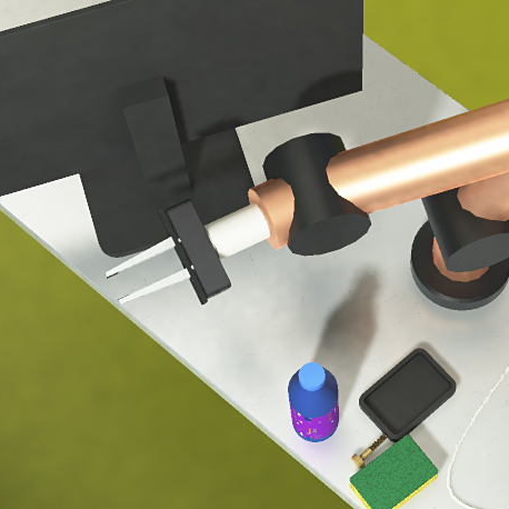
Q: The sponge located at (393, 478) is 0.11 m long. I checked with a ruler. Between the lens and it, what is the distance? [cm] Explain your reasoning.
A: Real size = 11.0 cm (from the question)
Endpoints: (362, 501), (424, 454)
Size in pixels = √((424 - 362)² + (501 - 454)²) = 78 px
Focal length ≈ 1410 px
Distance from the camera = focal length · real size / size in pixels = 1410 · 11.0 / 78 = 198.8 cm
